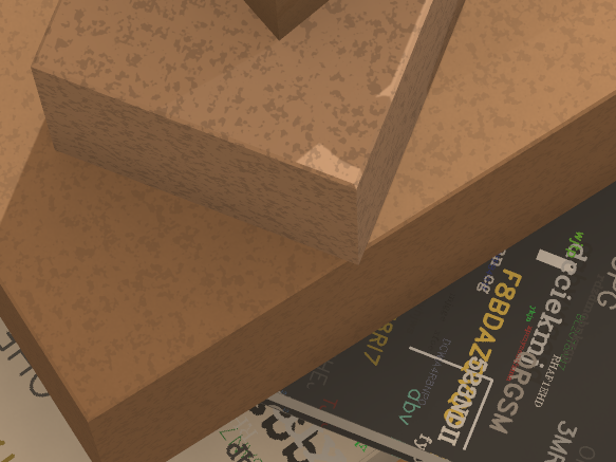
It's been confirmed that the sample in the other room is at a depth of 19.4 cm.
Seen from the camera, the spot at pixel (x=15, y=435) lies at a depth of 109 cm.
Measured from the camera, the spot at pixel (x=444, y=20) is 96.4 cm away.
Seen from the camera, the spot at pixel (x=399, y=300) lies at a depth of 105.5 cm.
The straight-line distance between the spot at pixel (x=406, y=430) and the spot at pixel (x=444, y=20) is 14 cm.
